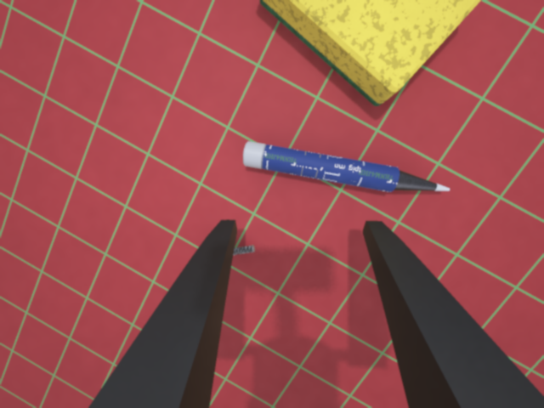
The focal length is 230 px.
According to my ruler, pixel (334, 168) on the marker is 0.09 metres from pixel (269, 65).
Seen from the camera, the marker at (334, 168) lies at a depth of 0.16 metres.
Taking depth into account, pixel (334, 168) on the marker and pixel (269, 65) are 0.09 metres apart.
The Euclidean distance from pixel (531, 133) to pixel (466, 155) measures 0.04 metres.
